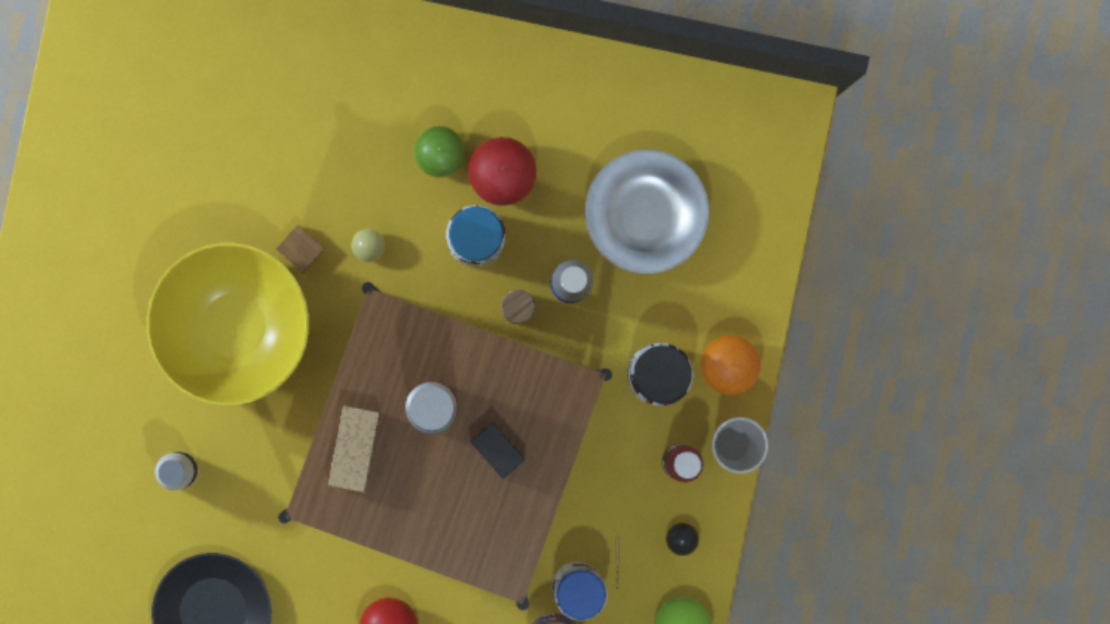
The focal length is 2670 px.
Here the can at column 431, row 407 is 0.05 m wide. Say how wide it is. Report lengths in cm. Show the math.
True size ≈ 5.0 cm (from the question)
There's nothing to calculate: the width is 5.0 cm.
